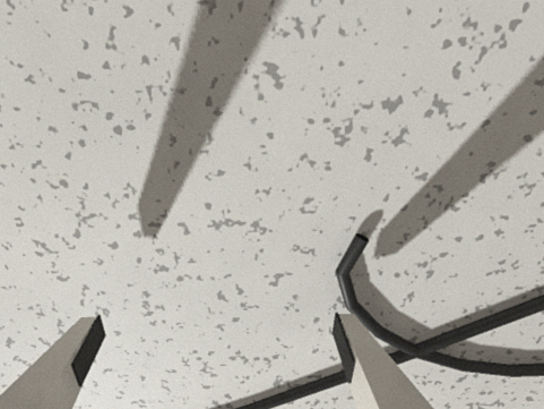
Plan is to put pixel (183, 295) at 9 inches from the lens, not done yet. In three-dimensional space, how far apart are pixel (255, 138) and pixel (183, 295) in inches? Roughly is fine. Roughly 3 inches.
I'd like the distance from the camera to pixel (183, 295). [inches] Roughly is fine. About 5 inches from the camera.
